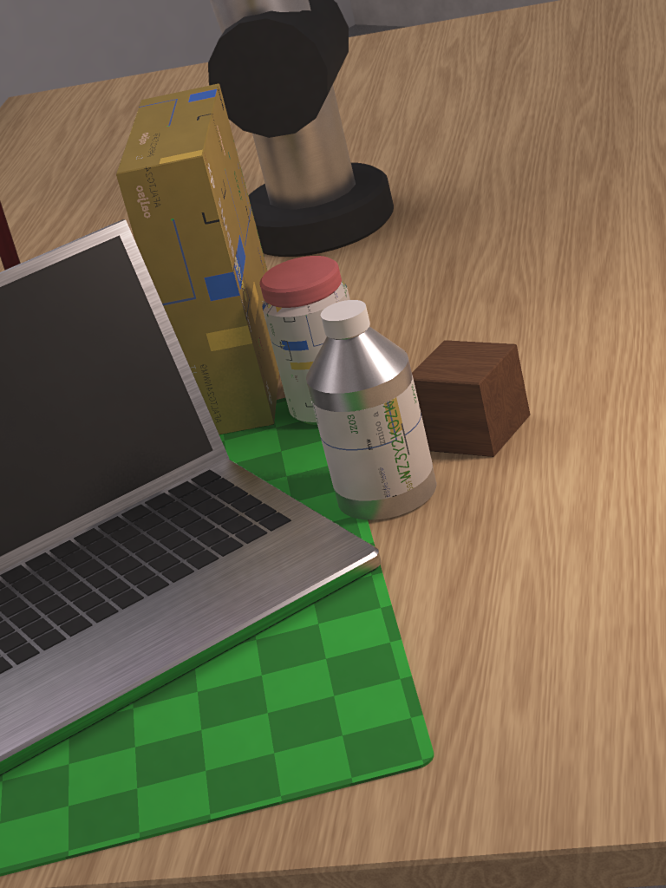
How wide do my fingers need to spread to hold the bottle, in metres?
0.07 m
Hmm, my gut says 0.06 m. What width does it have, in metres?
0.07 m
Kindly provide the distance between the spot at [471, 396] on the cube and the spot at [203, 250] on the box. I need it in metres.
0.22 m
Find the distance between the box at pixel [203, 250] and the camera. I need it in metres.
1.36 m
